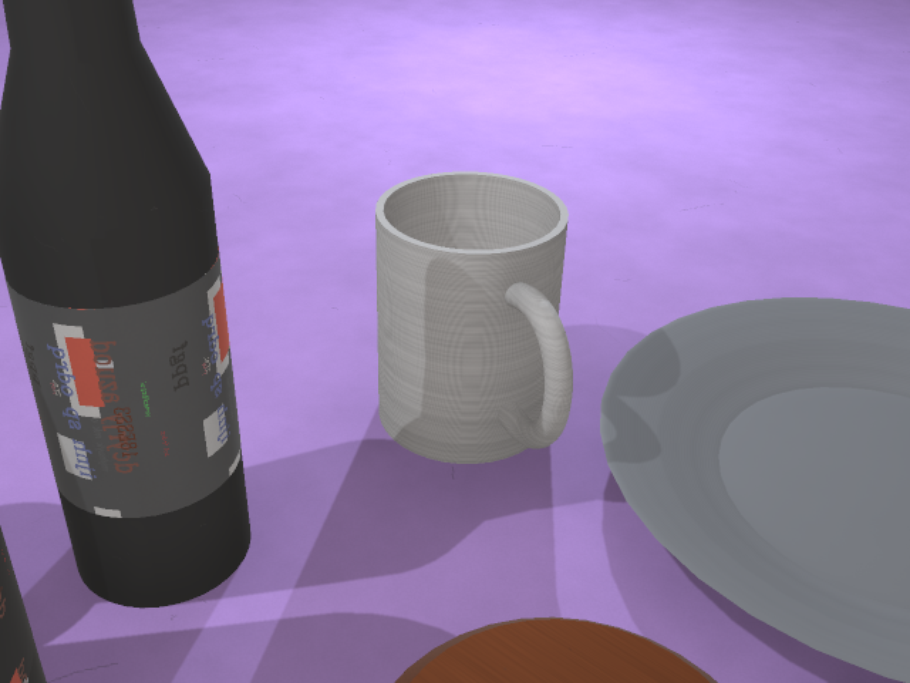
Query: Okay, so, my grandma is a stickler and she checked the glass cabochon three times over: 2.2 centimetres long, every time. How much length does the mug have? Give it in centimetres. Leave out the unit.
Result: 11.8
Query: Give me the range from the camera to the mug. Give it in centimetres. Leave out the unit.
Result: 35.6
